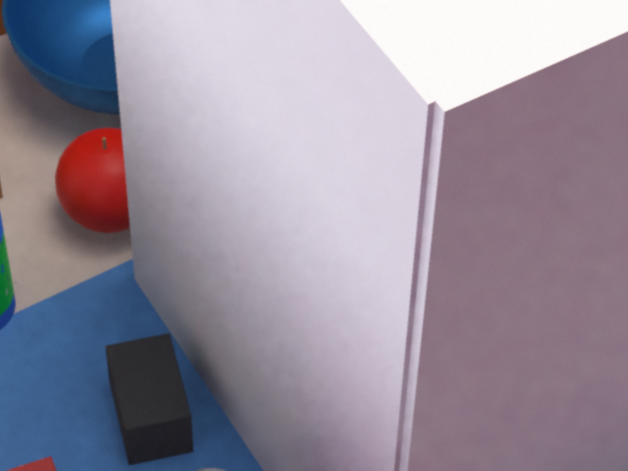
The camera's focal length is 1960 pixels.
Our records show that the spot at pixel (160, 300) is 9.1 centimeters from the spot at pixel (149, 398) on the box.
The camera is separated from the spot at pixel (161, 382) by 117.2 centimeters.
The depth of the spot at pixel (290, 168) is 92.7 centimeters.
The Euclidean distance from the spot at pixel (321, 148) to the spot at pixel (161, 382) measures 33 centimeters.
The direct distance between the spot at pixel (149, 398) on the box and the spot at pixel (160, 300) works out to 9.1 centimeters.
